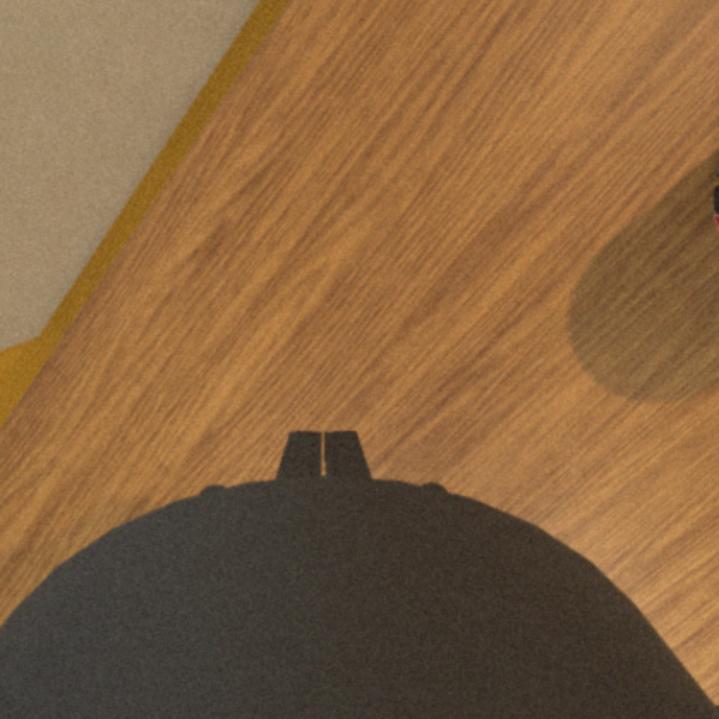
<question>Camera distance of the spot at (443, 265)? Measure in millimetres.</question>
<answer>About 285 mm</answer>
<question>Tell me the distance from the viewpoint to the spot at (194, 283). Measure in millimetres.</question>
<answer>About 294 mm</answer>
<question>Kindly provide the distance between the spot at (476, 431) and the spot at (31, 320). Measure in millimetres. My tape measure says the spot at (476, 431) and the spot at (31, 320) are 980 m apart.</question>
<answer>It looks closer to 985 mm, so I'd double-check that 980 m.</answer>
